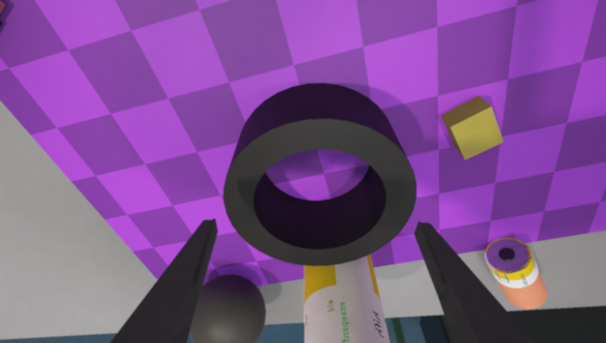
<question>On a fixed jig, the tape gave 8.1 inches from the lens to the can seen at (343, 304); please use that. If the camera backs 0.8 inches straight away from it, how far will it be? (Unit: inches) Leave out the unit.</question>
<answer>8.9</answer>
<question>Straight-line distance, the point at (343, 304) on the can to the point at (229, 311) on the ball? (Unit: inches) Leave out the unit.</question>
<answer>4.4</answer>
